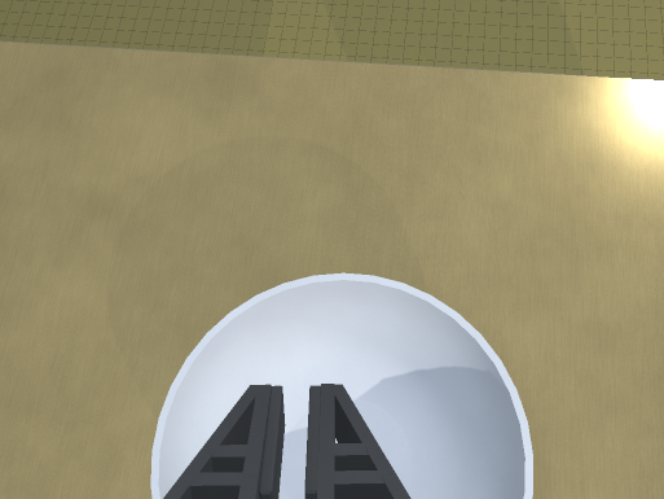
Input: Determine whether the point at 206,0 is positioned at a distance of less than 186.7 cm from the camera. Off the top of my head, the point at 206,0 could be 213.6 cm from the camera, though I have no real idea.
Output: yes
